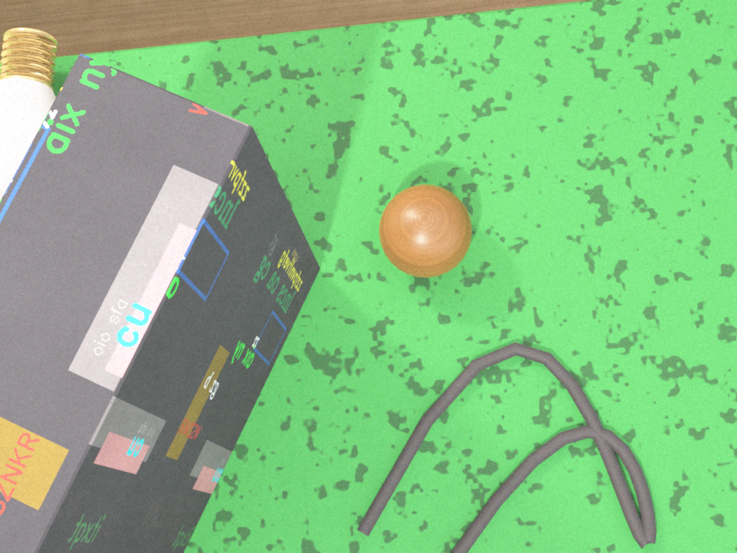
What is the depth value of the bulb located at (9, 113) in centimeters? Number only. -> 55.6
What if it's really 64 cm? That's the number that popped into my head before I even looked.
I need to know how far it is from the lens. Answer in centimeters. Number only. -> 55.6
